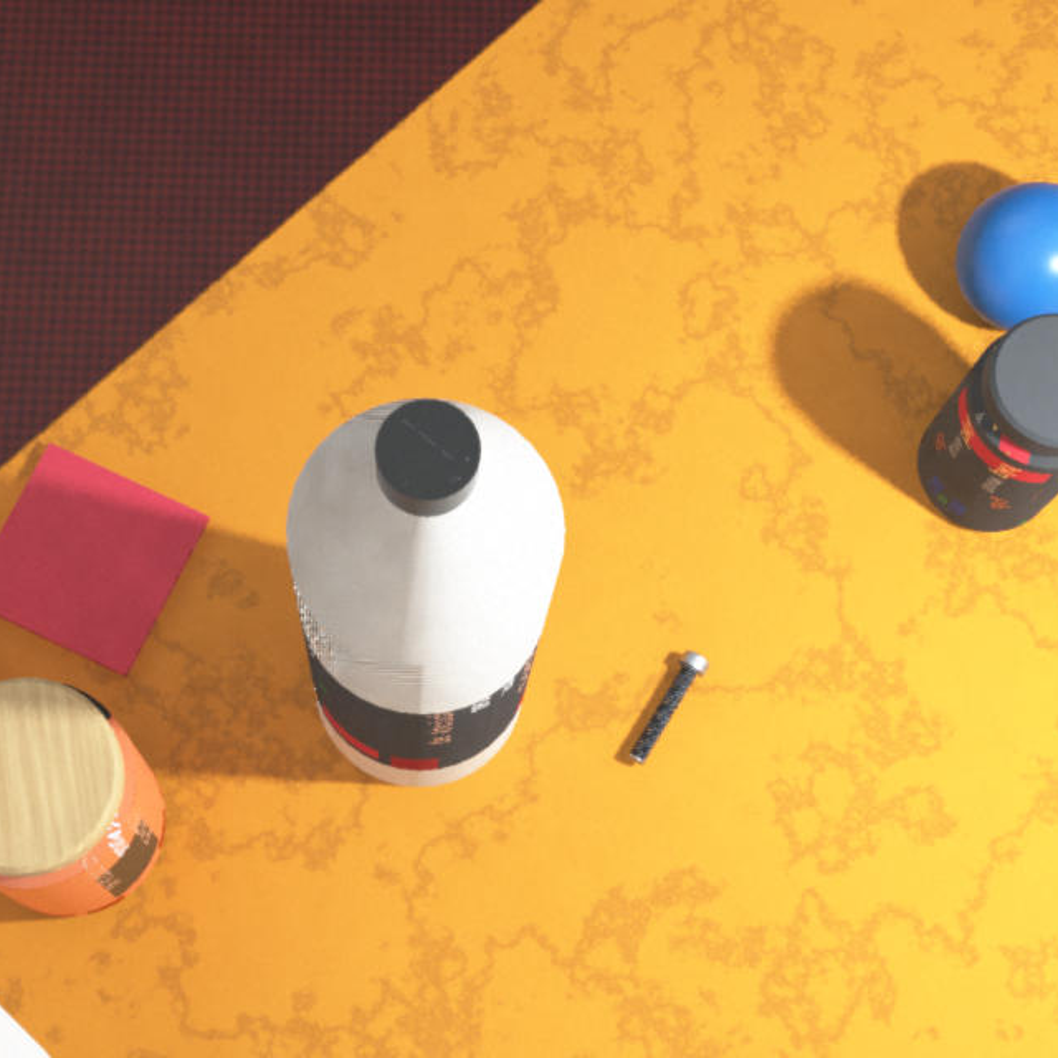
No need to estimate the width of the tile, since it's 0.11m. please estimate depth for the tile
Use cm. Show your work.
Real size ≈ 11.0 cm (given)
Edges: (8, 519), (168, 598)
Size in the image = √((168 − 8)² + (598 − 519)²) = 178 px
Focal length ≈ 2060 px
Distance = focal length × real size ÷ size in the image = 2060 × 11.0 ÷ 178 = 127.3 cm
